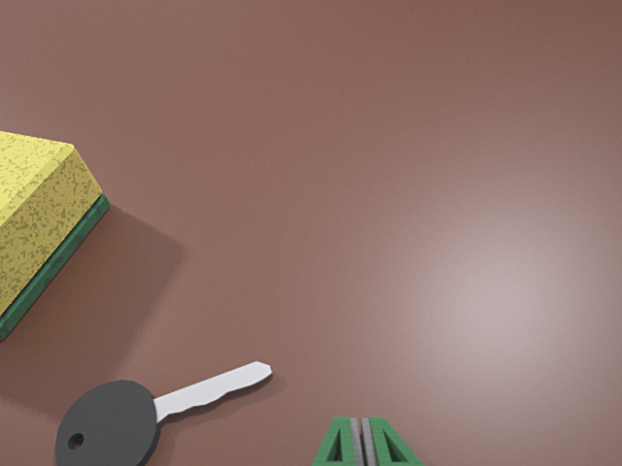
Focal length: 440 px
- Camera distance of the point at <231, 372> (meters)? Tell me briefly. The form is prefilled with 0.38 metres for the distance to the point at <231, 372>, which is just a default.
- The depth is 0.119 metres.
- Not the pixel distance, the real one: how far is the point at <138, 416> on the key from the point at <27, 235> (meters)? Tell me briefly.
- approx 0.066 metres
